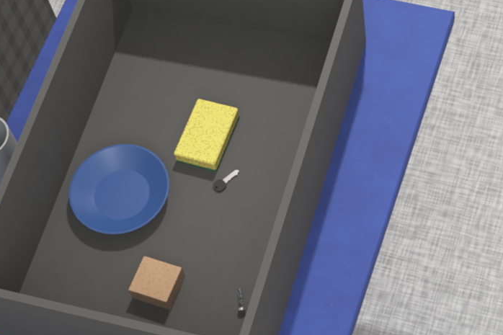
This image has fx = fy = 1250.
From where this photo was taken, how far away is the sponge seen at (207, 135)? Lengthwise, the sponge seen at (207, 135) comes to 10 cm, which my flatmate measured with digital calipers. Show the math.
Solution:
Actual span ≈ 10.0 cm (given)
Edge pixels: (193, 166), (220, 103)
Span in the image = sqrt((220 - 193)^2 + (166 - 103)^2) = 69 px
Depth = focal length * actual span / span in the image = 1250 * 10.0 / 69 = 181.2 cm
